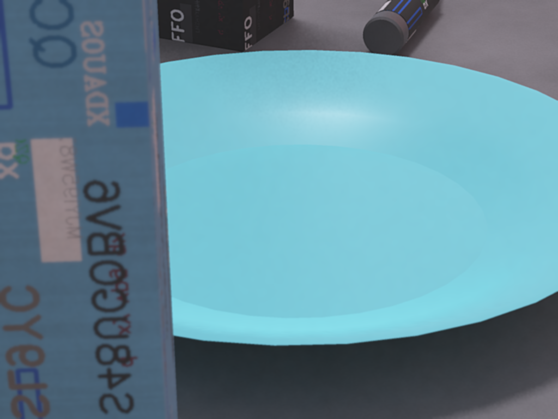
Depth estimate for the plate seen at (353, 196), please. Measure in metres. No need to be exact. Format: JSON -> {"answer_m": 0.55}
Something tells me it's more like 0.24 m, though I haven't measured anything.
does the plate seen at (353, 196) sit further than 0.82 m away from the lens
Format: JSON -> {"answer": false}
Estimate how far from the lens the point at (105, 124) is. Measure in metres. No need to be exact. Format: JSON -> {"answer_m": 0.25}
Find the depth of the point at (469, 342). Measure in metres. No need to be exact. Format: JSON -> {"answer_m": 0.47}
